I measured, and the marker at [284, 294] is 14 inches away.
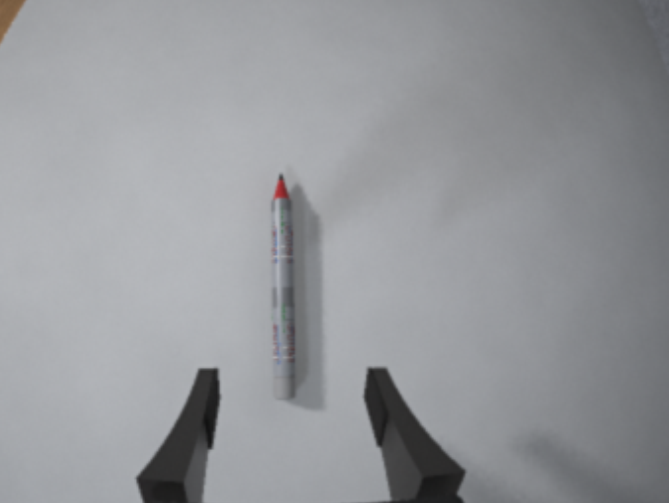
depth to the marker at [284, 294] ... 14 inches
